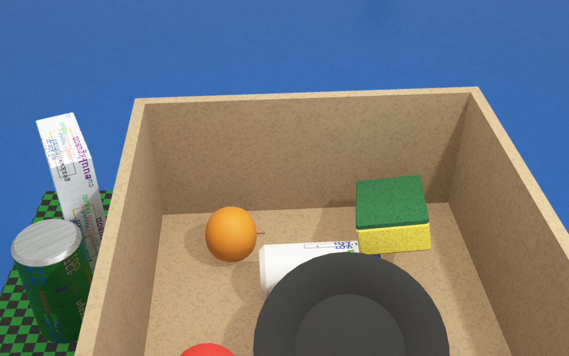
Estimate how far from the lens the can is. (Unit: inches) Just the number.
23.5
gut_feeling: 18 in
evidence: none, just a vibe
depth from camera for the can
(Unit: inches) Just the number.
23.5
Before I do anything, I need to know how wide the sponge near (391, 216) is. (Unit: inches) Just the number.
2.9
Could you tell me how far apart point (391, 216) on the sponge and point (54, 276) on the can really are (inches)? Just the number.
13.3
